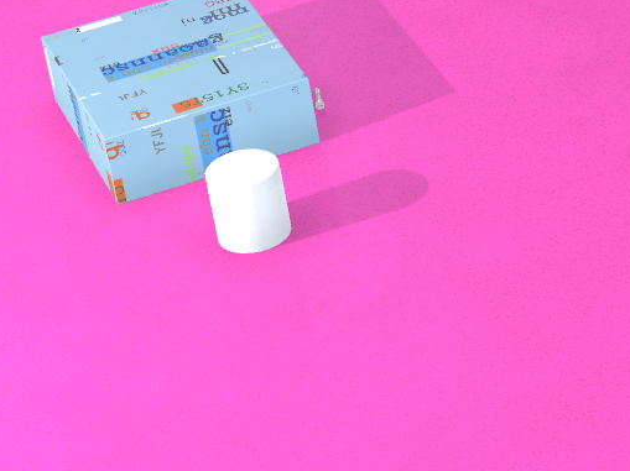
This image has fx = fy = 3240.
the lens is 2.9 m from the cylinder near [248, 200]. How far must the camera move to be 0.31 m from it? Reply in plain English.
It works out to 2.59 m.
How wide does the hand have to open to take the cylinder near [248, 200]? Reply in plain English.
0.07 m wide.
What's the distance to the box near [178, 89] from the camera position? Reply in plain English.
That's 3.06 m.
